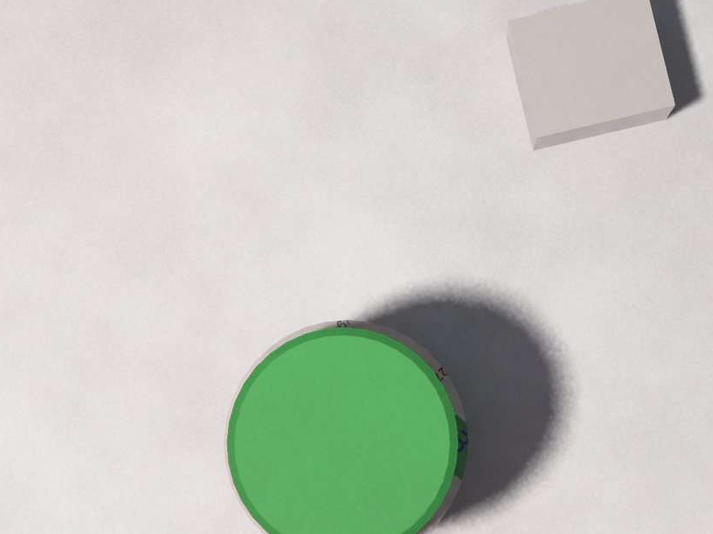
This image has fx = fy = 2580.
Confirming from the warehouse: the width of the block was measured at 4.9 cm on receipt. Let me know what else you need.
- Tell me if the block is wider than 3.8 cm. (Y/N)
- Y
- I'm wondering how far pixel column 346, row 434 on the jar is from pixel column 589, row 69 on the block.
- 16.8 cm
